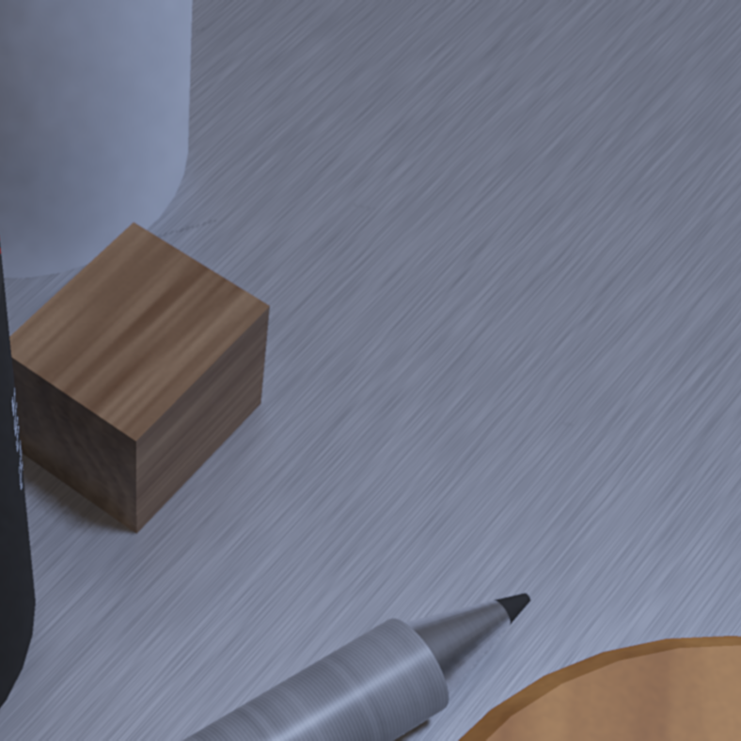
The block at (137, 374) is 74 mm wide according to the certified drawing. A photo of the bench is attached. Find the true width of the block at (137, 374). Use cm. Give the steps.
Physical span ≈ 7.4 cm, as given
No estimate is needed, so the answer is 7.4 cm.
